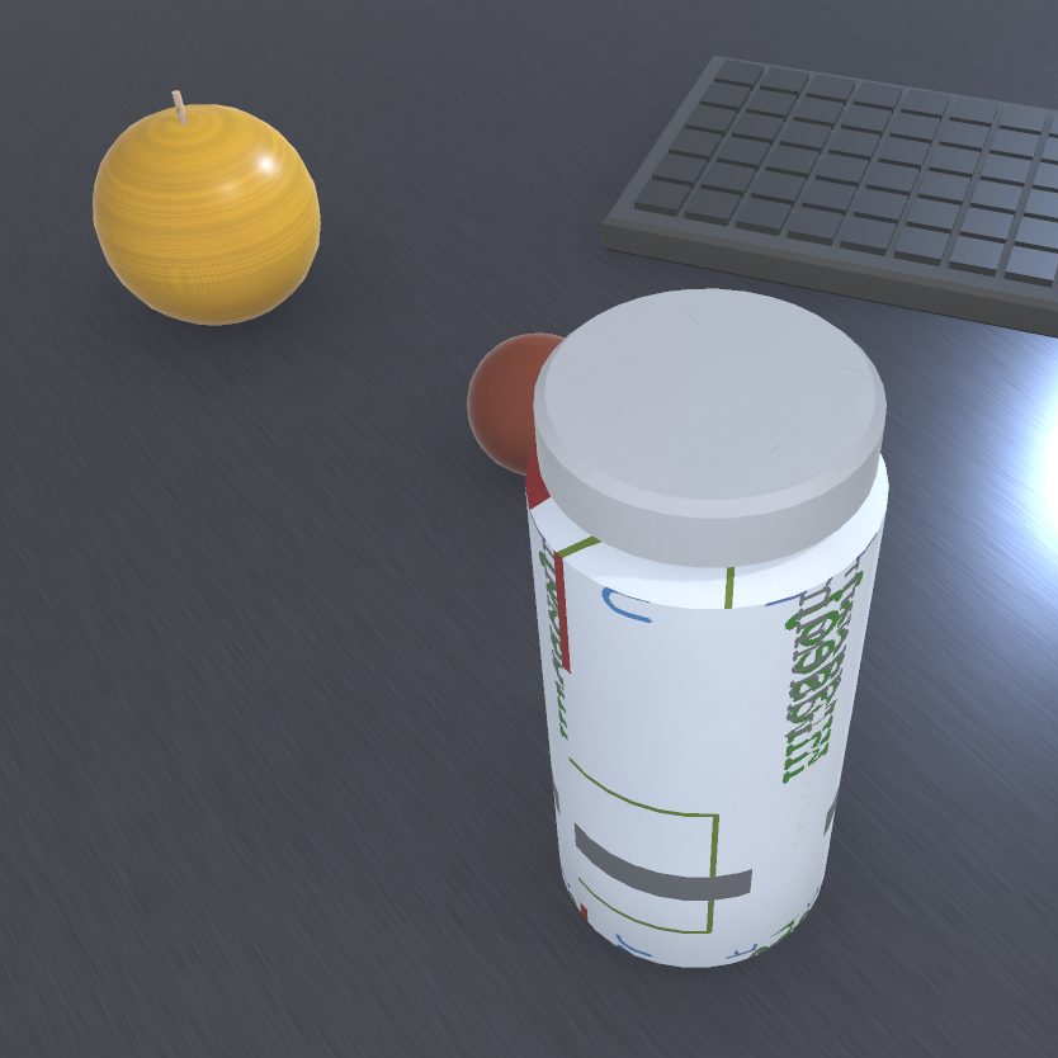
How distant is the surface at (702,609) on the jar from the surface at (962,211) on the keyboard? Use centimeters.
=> 33.2 cm
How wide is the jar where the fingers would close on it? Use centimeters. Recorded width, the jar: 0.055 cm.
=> Roughly 6 cm. The 0.055 cm figure must have the wrong number or unit.
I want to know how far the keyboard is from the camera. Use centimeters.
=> 50.7 cm
